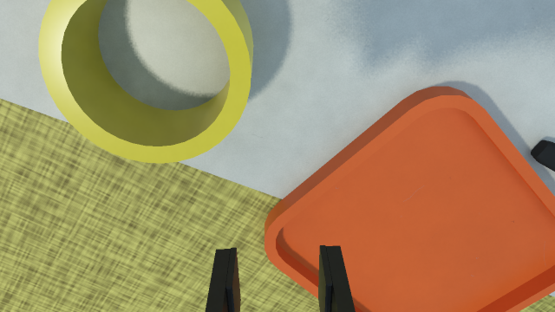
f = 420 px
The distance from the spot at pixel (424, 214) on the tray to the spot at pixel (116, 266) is 22.5 centimeters.
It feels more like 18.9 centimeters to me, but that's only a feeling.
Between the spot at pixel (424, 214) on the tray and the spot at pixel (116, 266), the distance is 22.5 centimeters.
